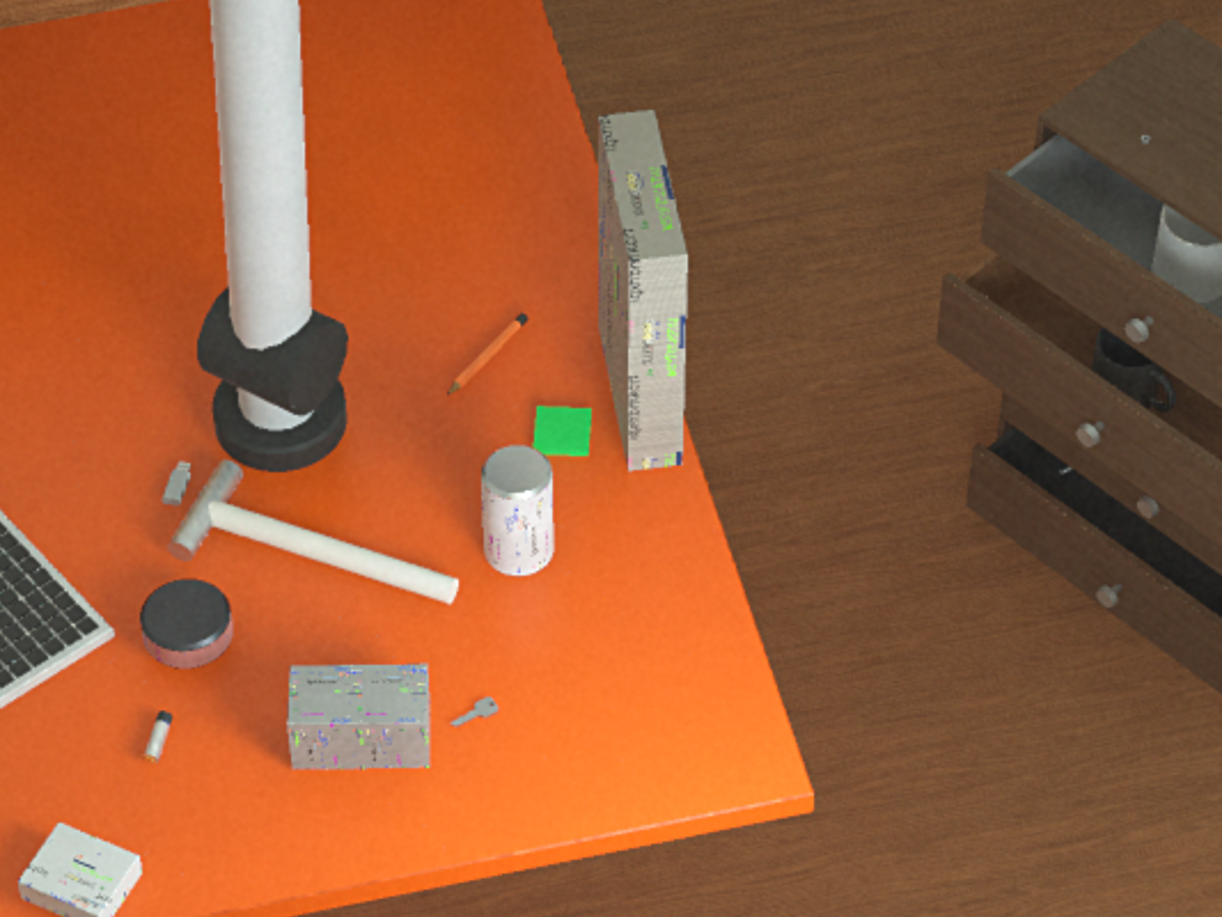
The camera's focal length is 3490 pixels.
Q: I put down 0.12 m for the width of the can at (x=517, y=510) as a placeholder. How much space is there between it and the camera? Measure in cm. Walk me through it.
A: Real size: about 6.4 cm
Endpoints: (482, 510), (551, 510)
Size in pixels = 551 - 482 = 69 px
Depth = focal length * real size / size in pixels = 3490 * 6.4 / 69 = 323.7 cm
